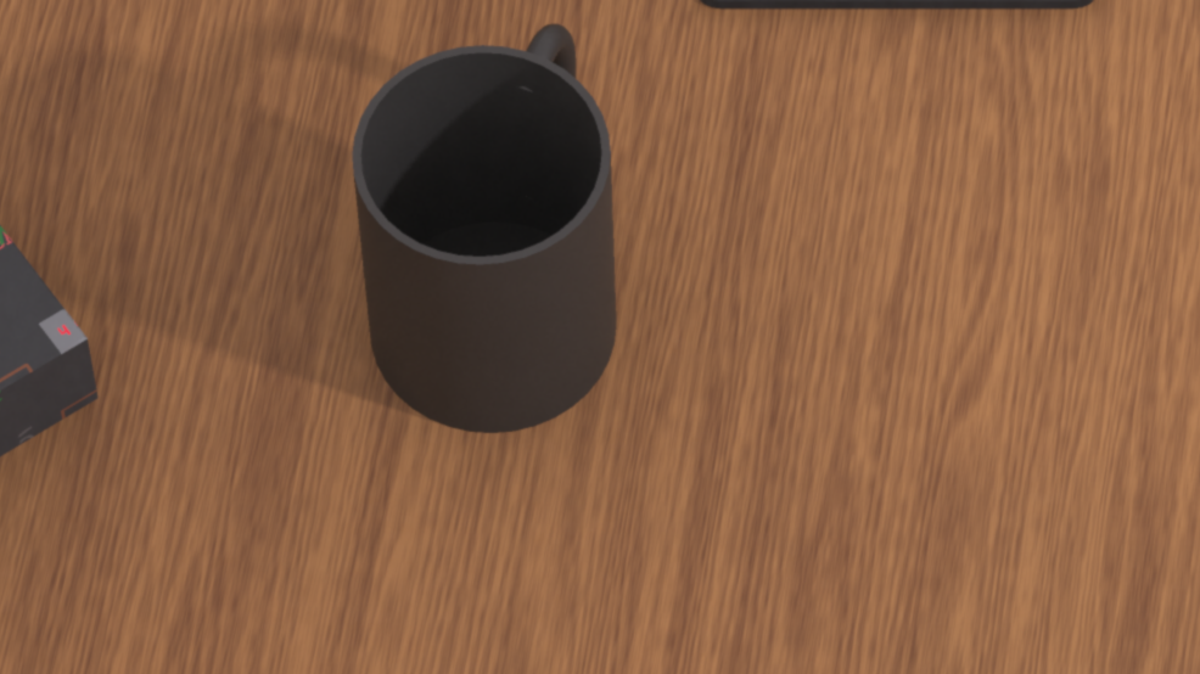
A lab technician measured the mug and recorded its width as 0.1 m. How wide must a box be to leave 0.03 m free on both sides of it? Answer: 0.16 m.
